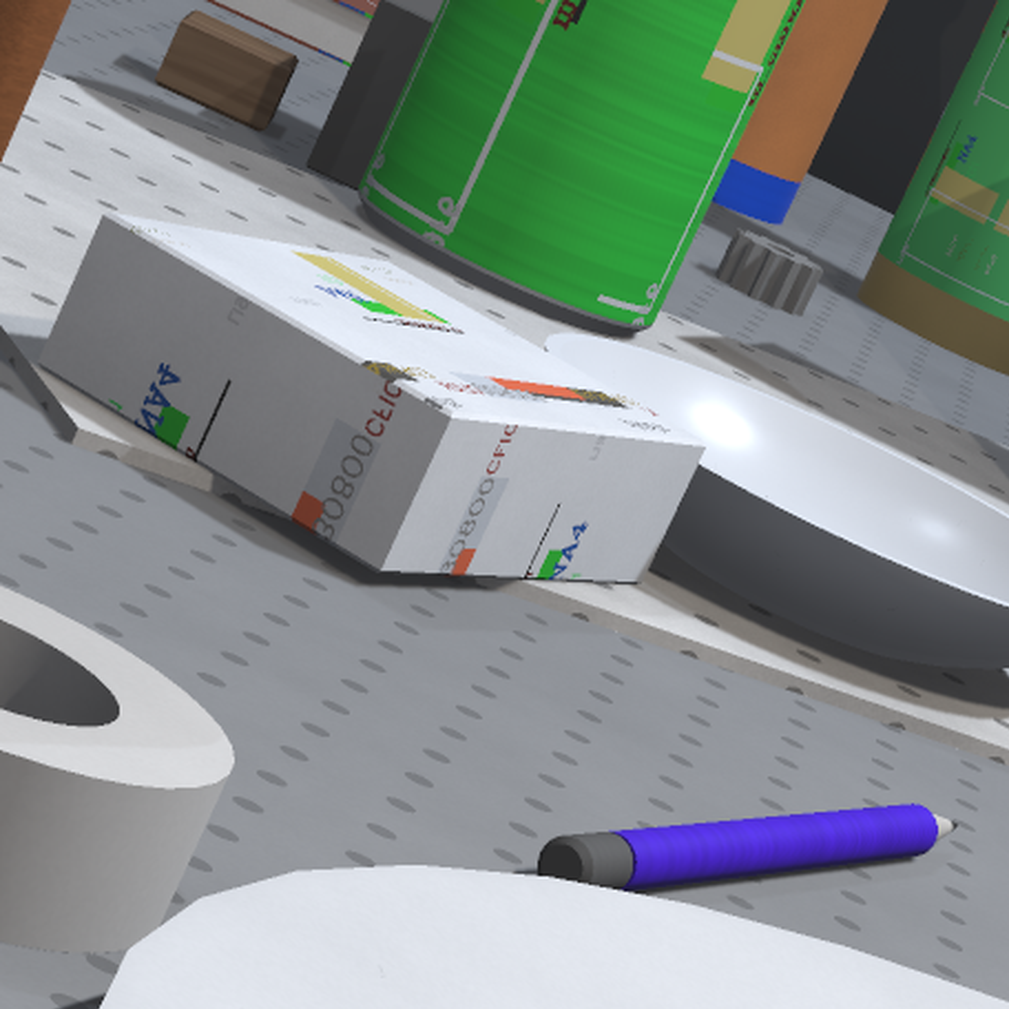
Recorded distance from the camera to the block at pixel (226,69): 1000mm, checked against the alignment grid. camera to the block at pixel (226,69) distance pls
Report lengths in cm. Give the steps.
Depth: about 100.0 cm (from the question)
So the depth is 100.0 cm.
